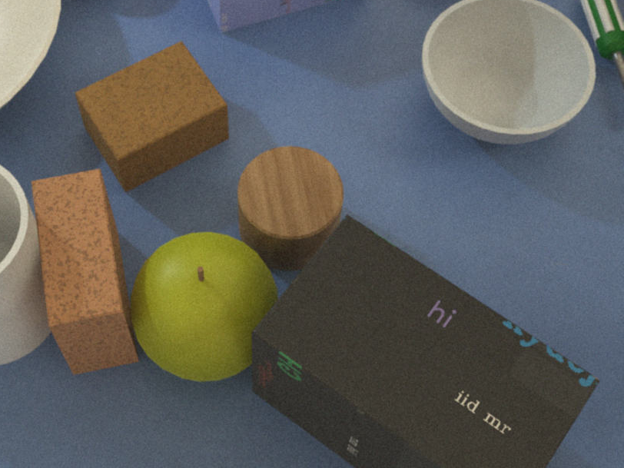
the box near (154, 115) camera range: 49.9cm.
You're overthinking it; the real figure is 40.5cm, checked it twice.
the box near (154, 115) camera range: 40.5cm.
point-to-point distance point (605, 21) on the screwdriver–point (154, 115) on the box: 20.2cm.
